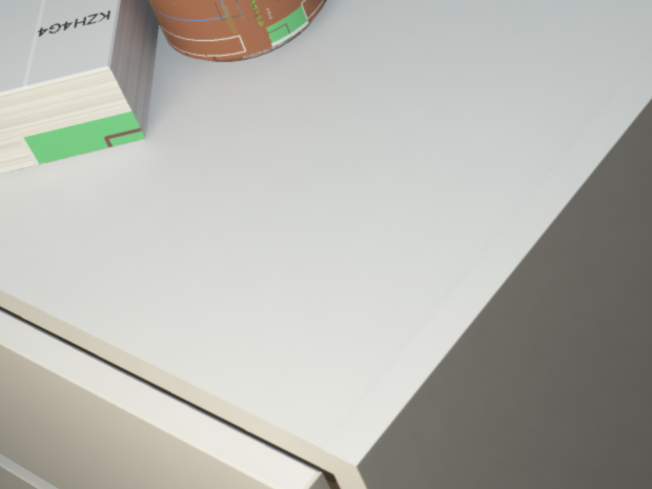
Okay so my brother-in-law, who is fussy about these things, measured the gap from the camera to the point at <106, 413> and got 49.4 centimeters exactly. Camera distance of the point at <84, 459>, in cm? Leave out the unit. 56.2
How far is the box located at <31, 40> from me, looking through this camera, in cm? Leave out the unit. 55.6
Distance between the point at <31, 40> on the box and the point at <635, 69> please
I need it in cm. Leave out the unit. 23.6
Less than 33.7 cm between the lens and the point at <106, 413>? No.
